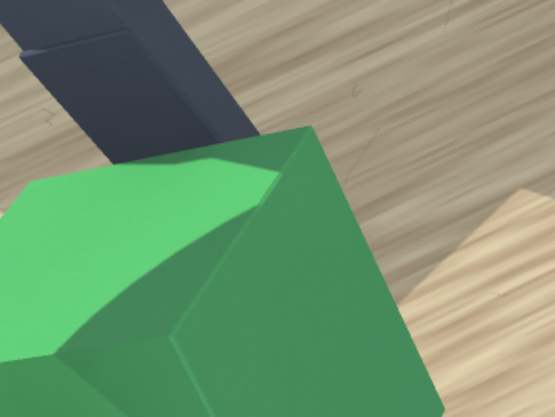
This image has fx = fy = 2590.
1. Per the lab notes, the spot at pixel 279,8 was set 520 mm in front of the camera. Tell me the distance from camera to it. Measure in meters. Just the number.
0.52
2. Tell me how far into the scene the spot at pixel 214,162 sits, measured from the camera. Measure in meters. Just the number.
0.363
